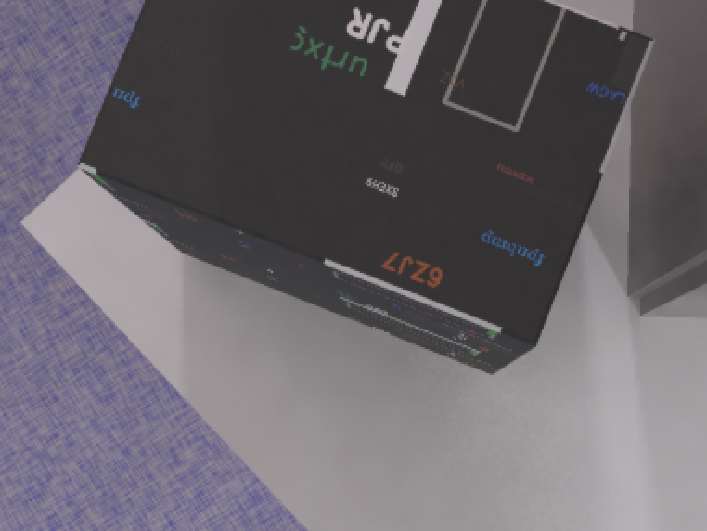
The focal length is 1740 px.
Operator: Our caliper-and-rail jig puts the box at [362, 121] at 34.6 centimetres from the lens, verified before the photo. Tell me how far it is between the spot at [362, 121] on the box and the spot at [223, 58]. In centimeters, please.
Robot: 3.1 centimetres.
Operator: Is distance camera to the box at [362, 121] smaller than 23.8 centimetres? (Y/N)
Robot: N.
